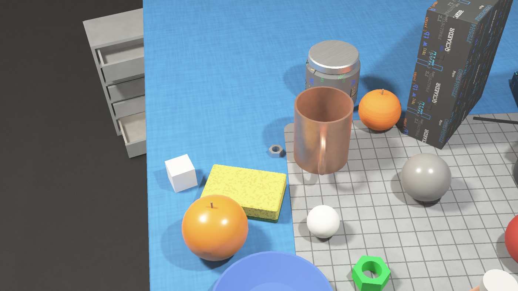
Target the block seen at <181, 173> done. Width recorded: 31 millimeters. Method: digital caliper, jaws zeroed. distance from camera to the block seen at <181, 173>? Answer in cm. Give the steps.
Physical size ≈ 3.1 cm, as given
Edge pixels: (168, 177), (194, 168)
Size in pixels = √((194 − 168)² + (177 − 168)²) = 28 px
Focal length ≈ 510 px
Depth = focal length × physical size / size in pixels = 510 × 3.1 / 28 = 56.5 cm
